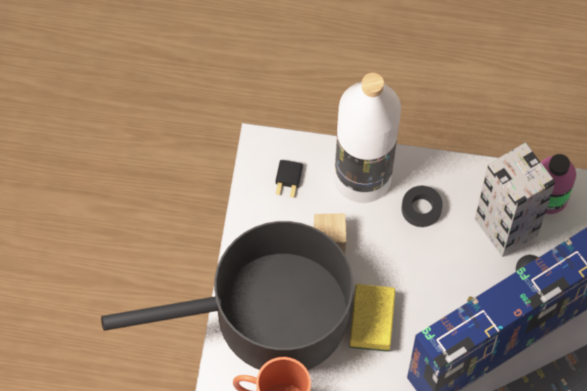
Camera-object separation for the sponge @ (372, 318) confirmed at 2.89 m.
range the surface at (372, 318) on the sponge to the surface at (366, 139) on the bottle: 0.27 m
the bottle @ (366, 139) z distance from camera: 2.79 m
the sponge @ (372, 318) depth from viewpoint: 2.89 m
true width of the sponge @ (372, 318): 0.06 m
